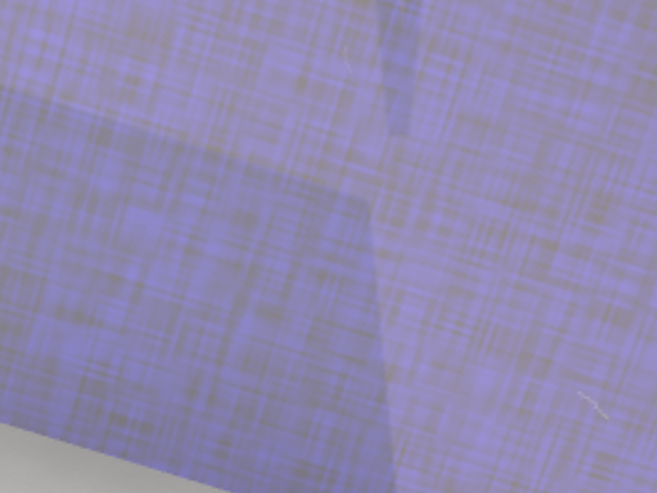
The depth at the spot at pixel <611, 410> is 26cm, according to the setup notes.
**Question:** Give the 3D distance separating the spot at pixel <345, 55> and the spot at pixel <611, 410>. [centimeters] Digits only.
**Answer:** 11

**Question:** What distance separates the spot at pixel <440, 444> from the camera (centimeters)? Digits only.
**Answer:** 25.8

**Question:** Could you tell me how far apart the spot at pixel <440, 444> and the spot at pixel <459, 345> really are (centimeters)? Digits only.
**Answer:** 2.6

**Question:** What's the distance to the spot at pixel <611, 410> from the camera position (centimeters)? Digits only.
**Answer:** 26

